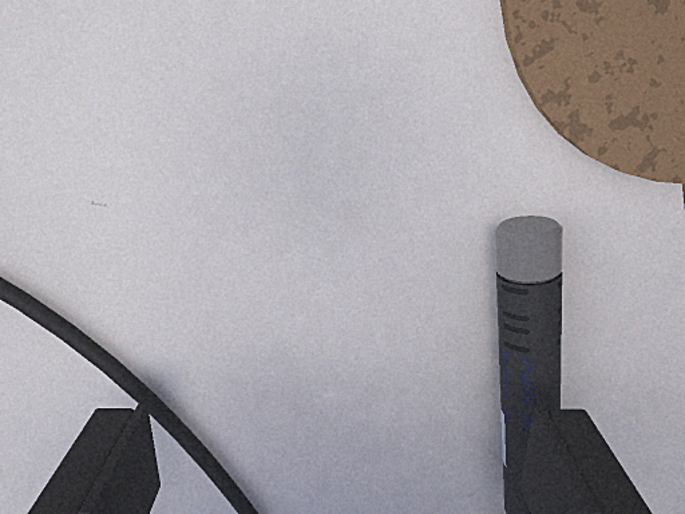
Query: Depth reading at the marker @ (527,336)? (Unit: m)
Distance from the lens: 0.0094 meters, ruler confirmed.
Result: 0.0094 meters can't be right. It looks like about 0.128 meters.
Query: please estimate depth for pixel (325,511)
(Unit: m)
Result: roughly 0.165 meters
